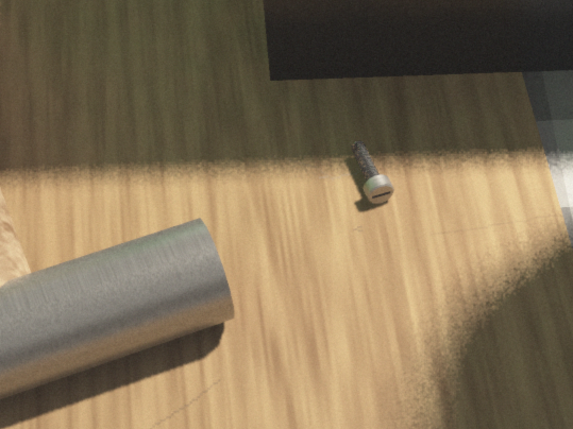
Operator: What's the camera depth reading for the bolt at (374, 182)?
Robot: Approximately 16.1 inches
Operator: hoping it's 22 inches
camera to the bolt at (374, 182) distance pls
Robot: Approximately 16.1 inches
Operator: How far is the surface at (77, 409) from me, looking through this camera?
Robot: Approximately 14.9 inches
